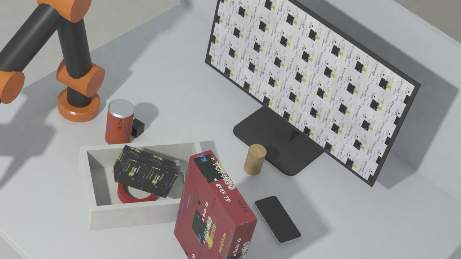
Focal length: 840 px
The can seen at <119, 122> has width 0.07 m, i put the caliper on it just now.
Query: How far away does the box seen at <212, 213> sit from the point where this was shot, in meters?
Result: around 1.94 m
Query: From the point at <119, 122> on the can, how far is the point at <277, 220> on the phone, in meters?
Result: around 0.5 m
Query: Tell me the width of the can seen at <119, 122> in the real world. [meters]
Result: 0.07 m
